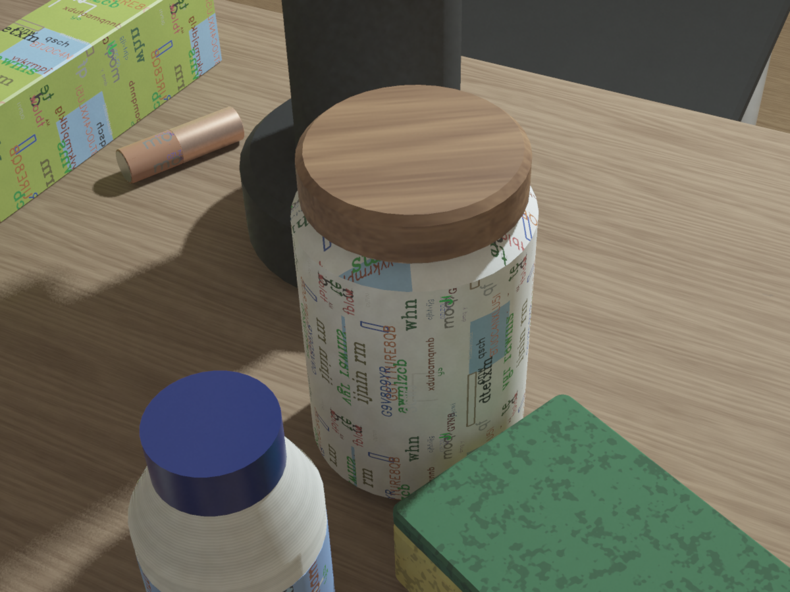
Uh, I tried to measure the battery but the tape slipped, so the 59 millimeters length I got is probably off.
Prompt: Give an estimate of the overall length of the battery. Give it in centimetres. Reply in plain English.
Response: I'd put the battery at 5.1 cm.

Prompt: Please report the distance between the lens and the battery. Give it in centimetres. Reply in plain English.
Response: Somewhere near 46.2 cm.

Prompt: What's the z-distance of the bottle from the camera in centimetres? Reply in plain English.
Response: Approximately 24.4 cm.

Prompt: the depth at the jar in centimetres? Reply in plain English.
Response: That's 28.4 cm.

